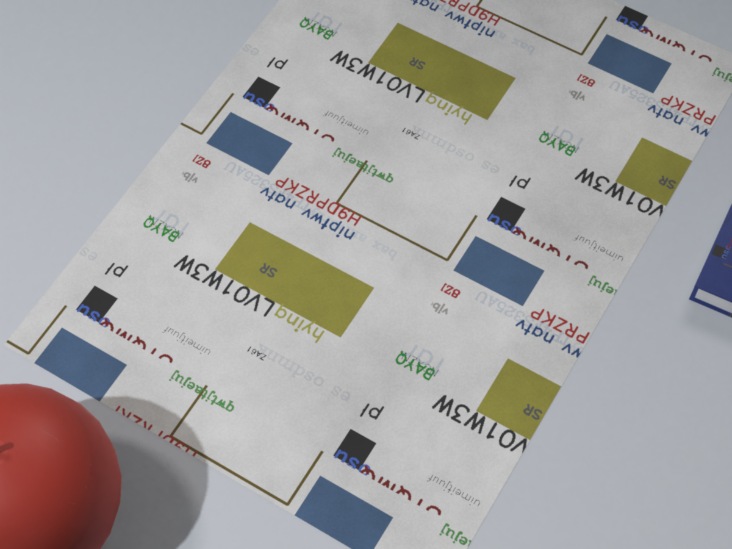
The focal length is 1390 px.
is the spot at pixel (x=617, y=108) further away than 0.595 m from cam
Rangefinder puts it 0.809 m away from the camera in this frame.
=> Yep
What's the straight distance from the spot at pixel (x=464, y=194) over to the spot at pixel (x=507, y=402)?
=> 0.128 m
